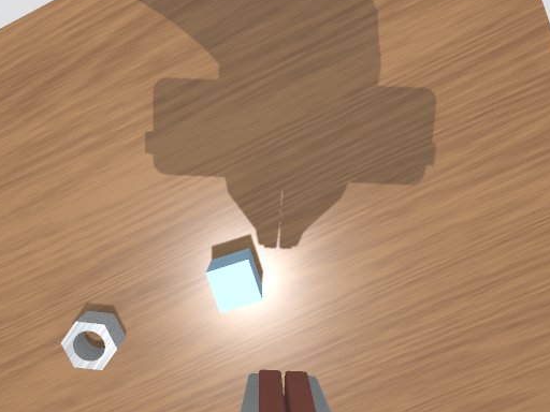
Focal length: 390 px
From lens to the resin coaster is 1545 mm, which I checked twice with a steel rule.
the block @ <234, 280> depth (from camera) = 187 mm
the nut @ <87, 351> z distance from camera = 206 mm
